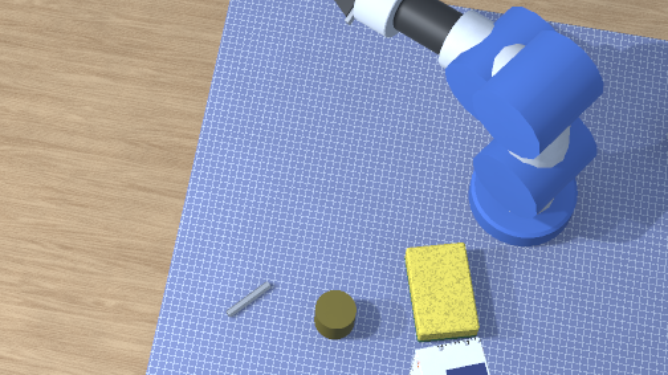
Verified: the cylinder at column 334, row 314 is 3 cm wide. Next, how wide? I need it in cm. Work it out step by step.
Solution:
Physical size ≈ 3.0 cm (your figure)
Answer: 3.0 cm
